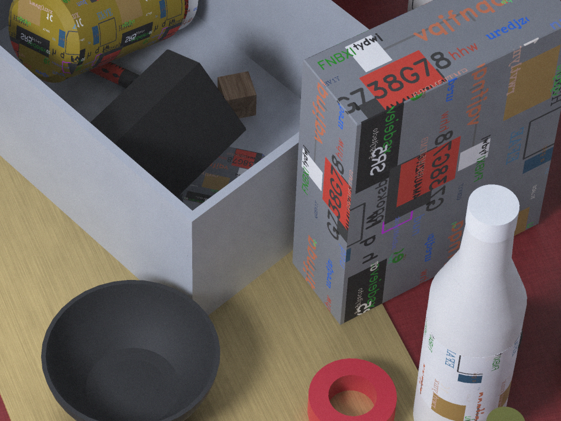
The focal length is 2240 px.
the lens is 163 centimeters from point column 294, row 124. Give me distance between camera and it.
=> The depth is 163 centimeters.
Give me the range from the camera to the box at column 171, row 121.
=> The camera is 151 centimeters from the box at column 171, row 121.
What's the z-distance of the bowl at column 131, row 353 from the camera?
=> That's 150 centimeters.
